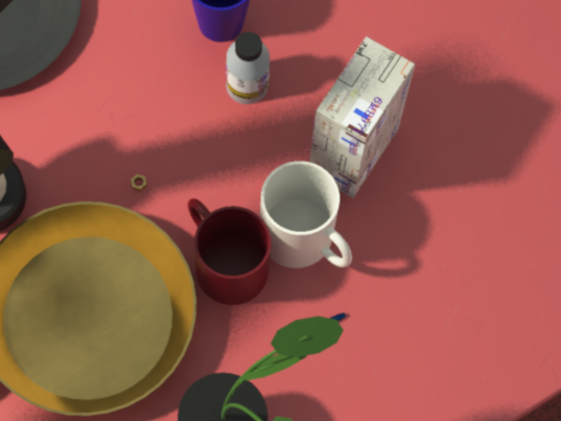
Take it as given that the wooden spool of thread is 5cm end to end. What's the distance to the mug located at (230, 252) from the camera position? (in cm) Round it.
181cm
